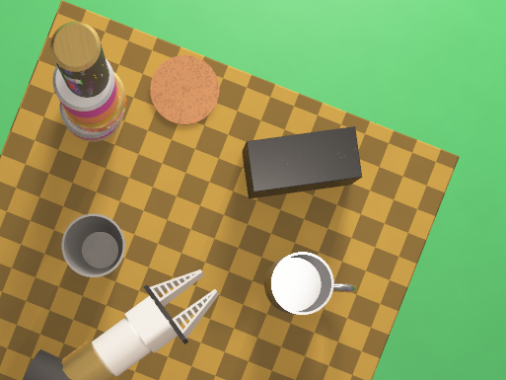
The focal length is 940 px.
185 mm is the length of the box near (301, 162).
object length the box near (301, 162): 185 mm.
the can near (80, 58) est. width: 62 mm.
